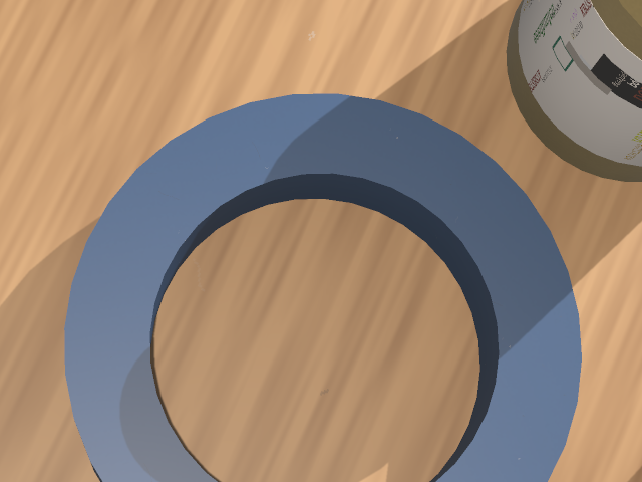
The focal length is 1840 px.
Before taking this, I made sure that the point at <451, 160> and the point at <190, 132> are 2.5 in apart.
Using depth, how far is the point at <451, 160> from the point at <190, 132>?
2.5 in

